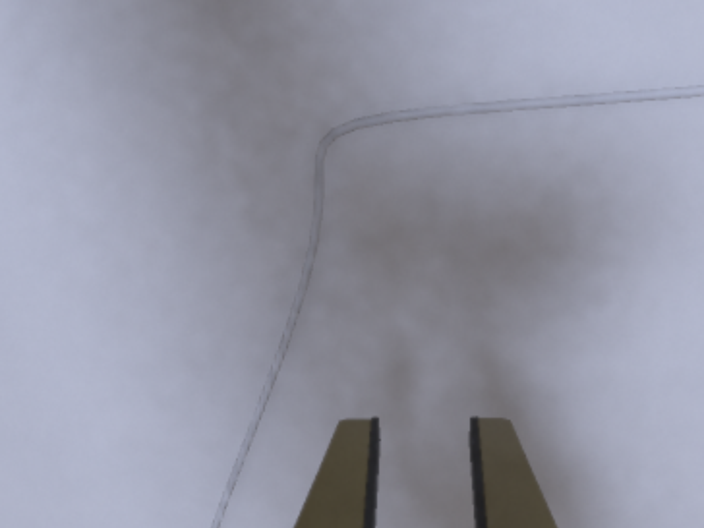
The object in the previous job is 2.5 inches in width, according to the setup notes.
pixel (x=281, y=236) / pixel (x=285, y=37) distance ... 2.6 inches
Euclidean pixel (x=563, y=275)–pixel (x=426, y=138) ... 2.8 inches
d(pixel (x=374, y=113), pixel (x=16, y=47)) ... 4.8 inches
